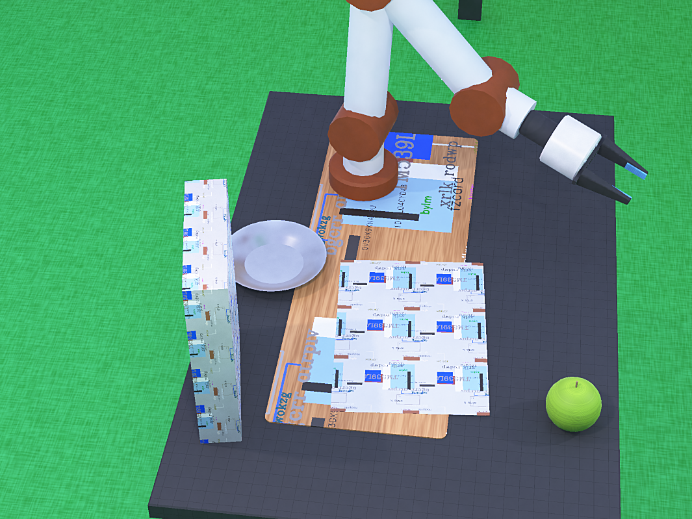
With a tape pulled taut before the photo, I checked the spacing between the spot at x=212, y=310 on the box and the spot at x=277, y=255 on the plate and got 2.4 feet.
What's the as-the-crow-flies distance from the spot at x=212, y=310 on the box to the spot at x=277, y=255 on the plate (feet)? 2.4 feet
